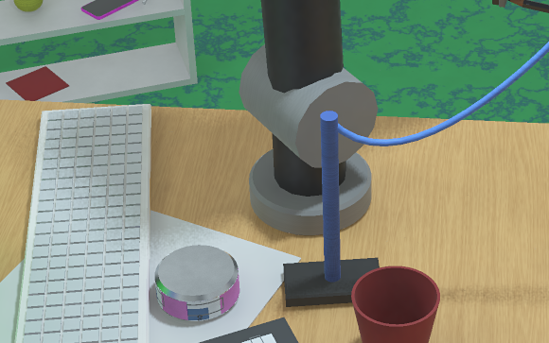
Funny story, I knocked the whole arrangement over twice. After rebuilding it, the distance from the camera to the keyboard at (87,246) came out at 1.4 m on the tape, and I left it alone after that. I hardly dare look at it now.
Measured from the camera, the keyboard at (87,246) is 1.4 m away.
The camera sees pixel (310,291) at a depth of 1.33 m.
